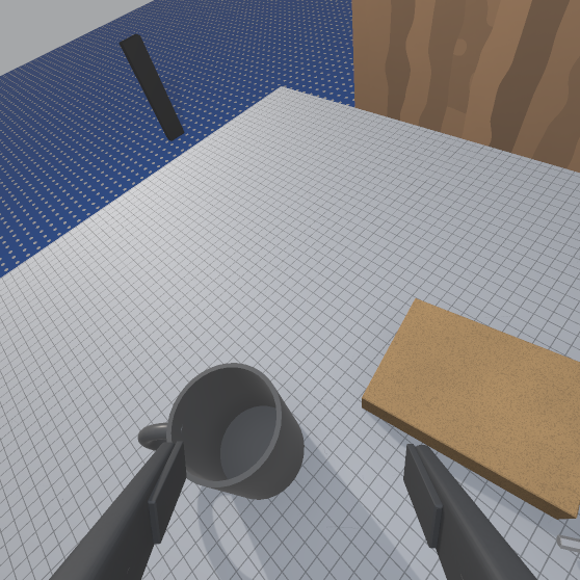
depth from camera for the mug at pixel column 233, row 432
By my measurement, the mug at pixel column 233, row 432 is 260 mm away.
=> 260 mm
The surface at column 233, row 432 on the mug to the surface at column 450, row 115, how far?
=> 638 mm
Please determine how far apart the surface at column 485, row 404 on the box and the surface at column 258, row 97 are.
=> 2051 mm
